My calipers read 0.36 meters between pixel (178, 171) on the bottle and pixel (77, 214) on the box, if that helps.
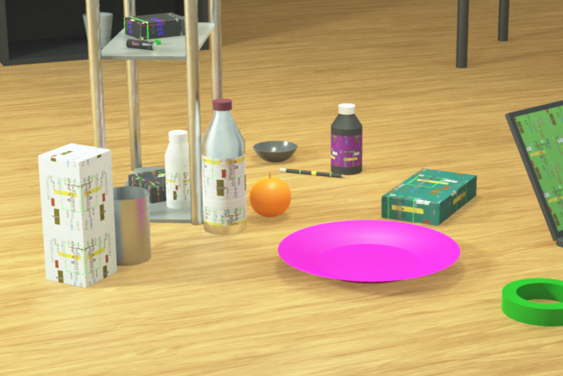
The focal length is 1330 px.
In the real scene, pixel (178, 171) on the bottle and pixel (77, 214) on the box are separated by 0.36 meters, point to point.
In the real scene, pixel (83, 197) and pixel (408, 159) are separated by 0.84 meters, point to point.
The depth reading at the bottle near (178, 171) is 2.2 meters.
